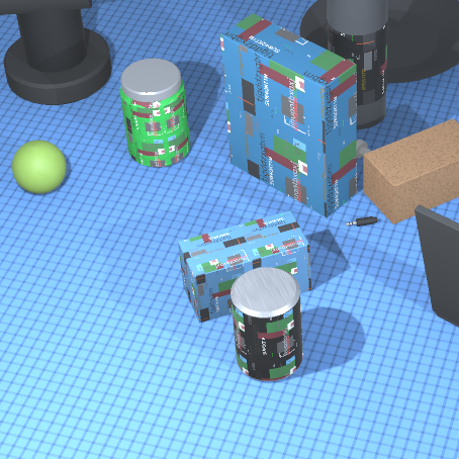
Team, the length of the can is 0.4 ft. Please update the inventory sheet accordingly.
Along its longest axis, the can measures 0.4 ft.
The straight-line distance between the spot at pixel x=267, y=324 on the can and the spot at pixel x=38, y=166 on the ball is 1.4 ft.
